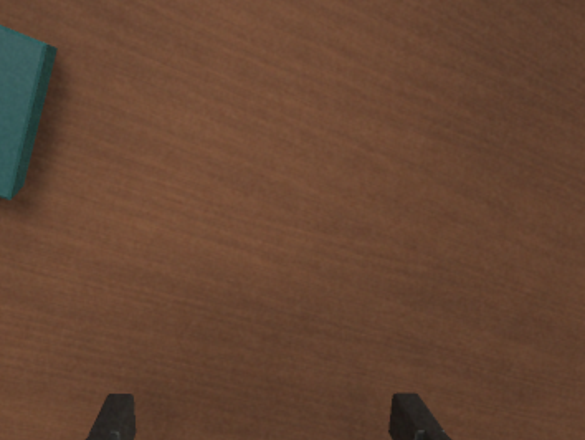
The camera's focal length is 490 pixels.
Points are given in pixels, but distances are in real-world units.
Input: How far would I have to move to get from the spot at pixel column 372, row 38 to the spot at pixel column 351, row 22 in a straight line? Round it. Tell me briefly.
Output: The distance is about 1 cm.
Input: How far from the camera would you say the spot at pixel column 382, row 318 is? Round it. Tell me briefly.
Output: I'd estimate 24 cm.
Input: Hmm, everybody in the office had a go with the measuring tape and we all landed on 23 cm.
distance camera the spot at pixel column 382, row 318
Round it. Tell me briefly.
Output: 23 cm from the camera.
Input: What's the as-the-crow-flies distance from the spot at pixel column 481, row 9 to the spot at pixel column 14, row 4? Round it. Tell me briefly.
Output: 16 cm
